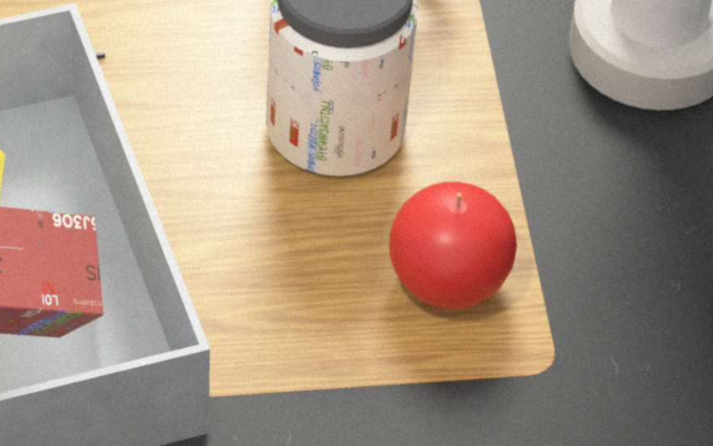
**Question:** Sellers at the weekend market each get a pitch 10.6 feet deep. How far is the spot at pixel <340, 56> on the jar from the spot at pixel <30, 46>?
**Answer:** Around 0.6 feet.

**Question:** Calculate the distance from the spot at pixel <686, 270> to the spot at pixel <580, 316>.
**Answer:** About 0.2 feet apart.

